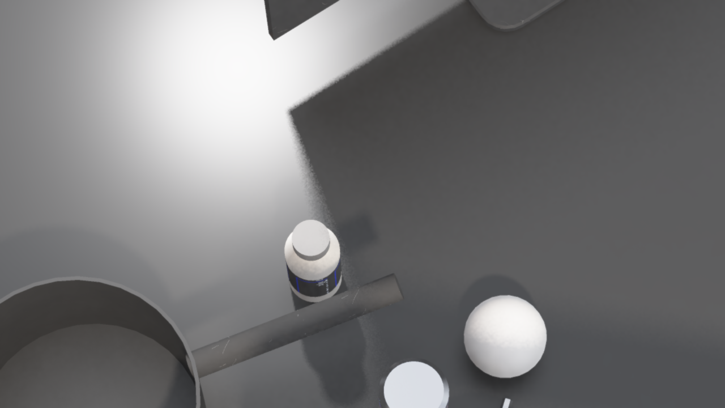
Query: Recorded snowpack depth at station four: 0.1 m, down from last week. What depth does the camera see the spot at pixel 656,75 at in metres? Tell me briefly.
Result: 1.74 m from the camera.
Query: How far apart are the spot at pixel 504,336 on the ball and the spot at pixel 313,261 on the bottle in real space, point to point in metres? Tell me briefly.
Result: Roughly 0.16 m in a straight line.
